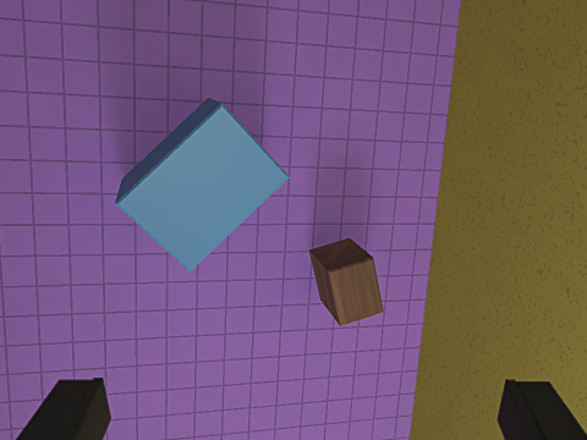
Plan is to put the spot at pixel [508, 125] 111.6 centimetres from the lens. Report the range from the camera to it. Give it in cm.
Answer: 87.3 centimeters.
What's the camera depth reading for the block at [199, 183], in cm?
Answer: 27.6 centimeters.
